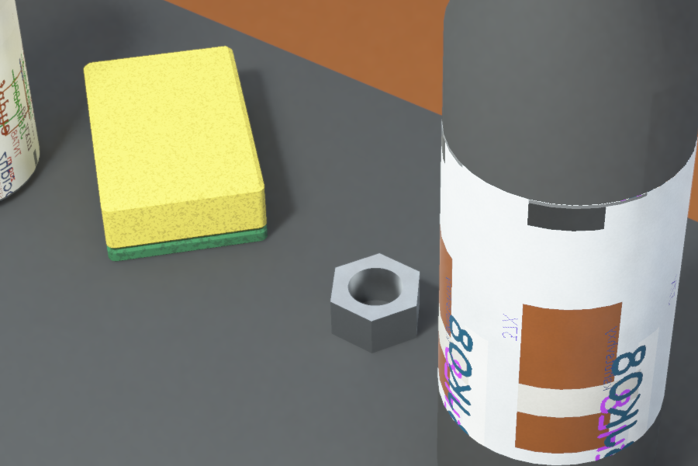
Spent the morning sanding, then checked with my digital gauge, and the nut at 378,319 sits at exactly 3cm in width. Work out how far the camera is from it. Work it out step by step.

Physical size: about 3.0 cm (from the question)
Edges: (330, 303), (419, 303)
Size in pixels = 419 - 330 = 89 px
Focal length: about 1820 px
Distance from the camera = focal length * physical size / size in pixels = 1820 * 3.0 / 89 = 61.3 cm
